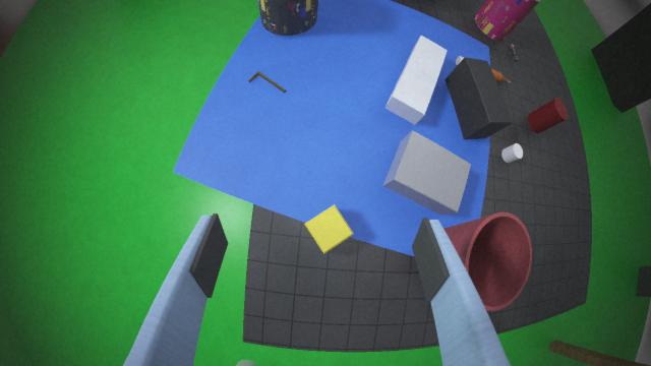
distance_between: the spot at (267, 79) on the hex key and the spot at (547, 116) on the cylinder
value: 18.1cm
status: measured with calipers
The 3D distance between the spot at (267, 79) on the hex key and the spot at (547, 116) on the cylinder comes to 18.1cm.
